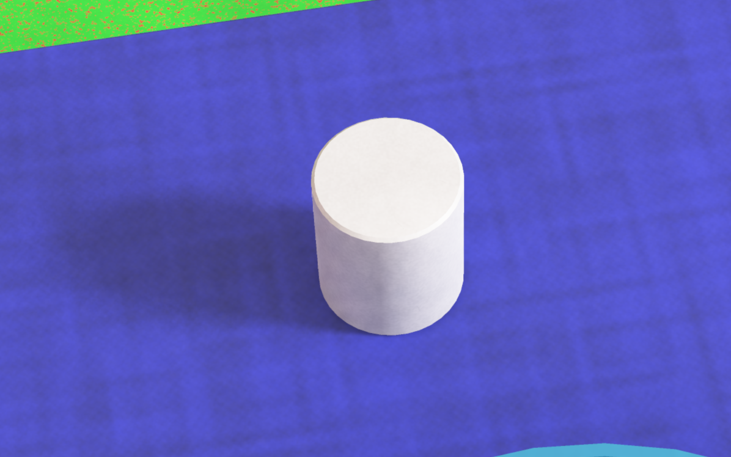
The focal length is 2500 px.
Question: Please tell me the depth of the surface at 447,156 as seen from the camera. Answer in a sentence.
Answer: It's roughly 556 mm from the lens.

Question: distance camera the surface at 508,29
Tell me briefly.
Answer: Around 627 mm.

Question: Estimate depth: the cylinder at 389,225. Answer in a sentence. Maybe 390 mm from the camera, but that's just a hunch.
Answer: The cylinder at 389,225 sits about 546 mm away.

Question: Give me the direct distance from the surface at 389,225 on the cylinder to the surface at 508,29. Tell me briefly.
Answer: Around 99 mm.

